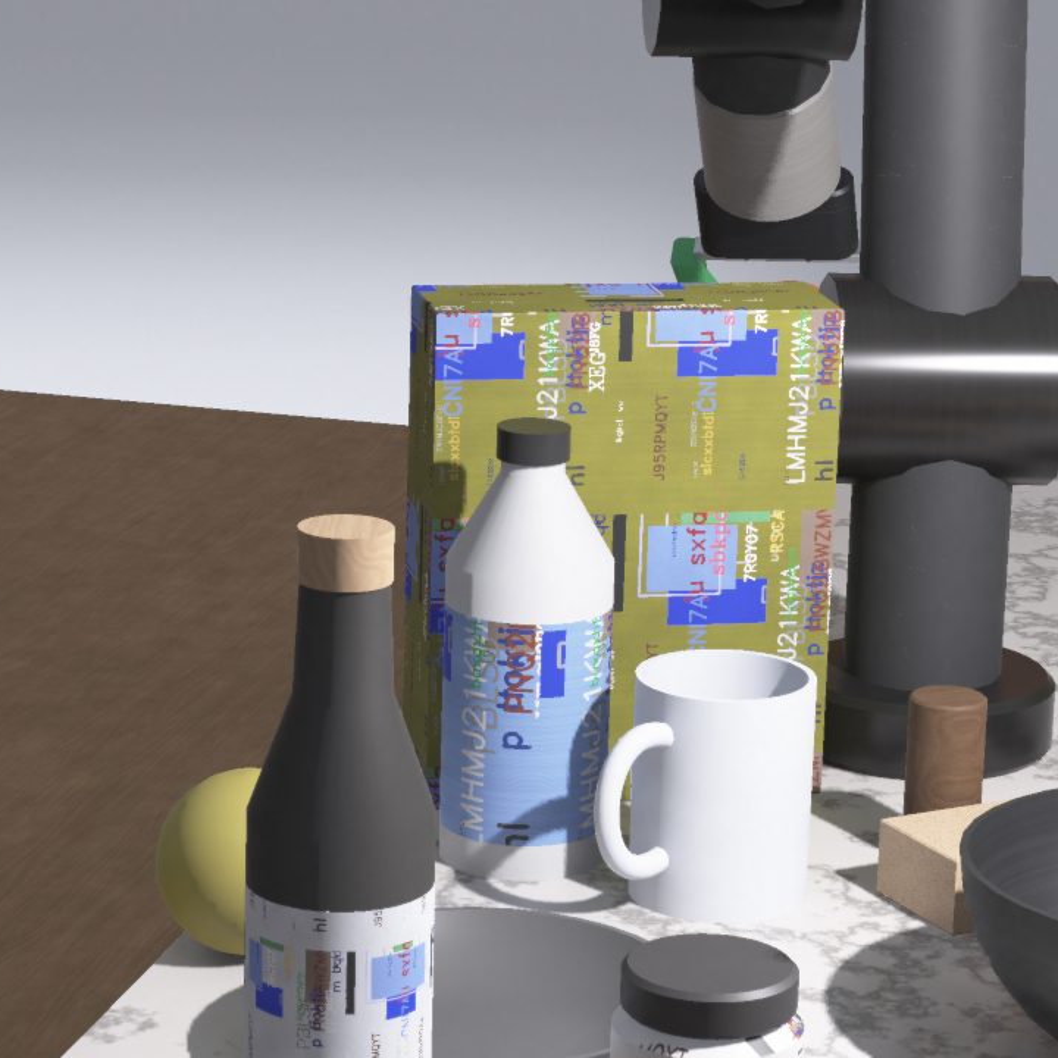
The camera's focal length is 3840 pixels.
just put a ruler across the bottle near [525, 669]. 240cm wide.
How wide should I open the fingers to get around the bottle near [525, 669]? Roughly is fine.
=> About 7cm, going by the photo. Is 240cm a typo?
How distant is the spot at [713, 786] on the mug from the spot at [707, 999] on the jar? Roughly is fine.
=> 35cm
